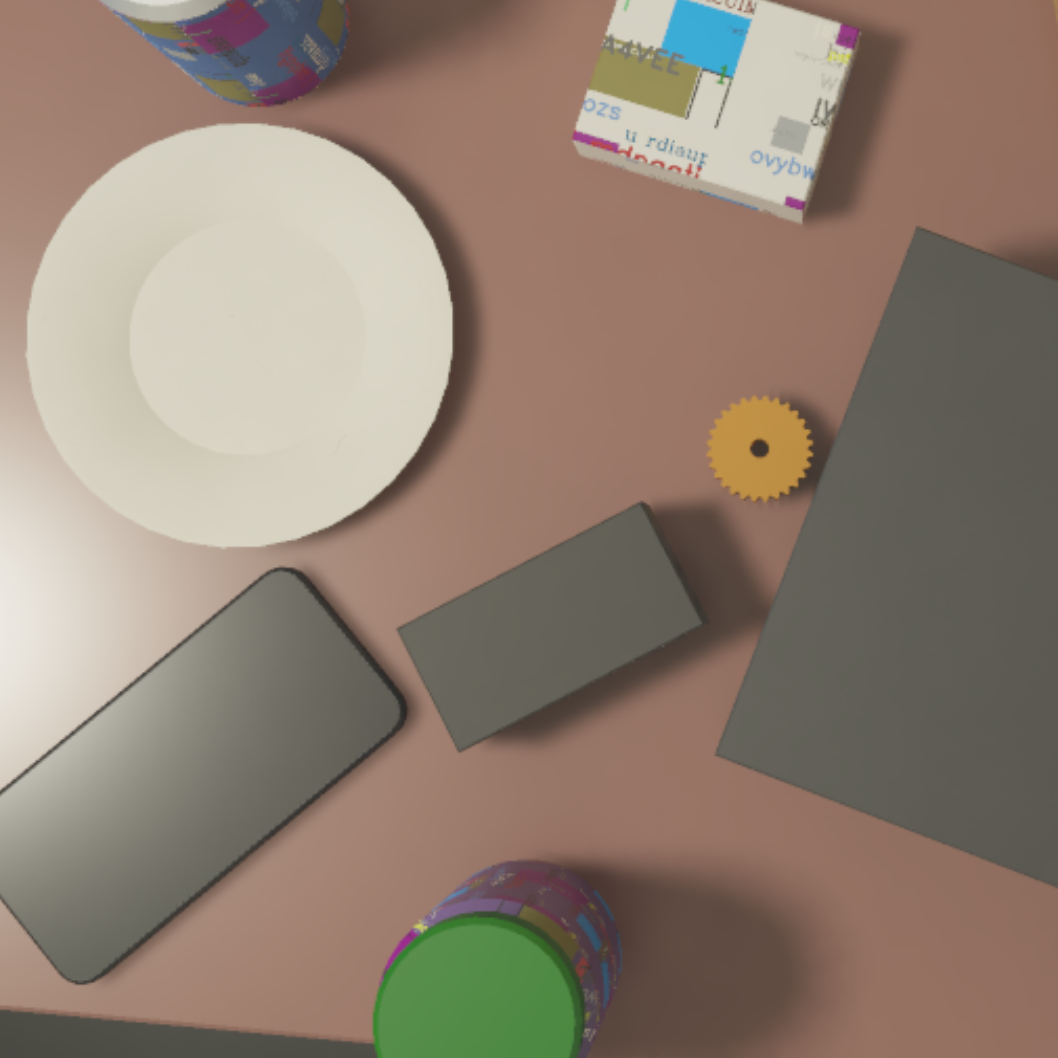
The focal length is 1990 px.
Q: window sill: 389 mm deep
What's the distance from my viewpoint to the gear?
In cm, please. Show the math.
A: True size ≈ 3.4 cm
Opposite edges: (713, 449), (807, 449)
Size in the image = 807 − 713 = 94 px
Distance from the camera = focal length × true size / size in the image = 1990 × 3.4 / 94 = 72.0 cm
